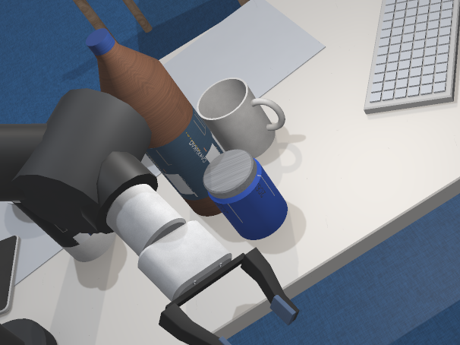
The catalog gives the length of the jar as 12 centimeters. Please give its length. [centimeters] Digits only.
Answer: 12
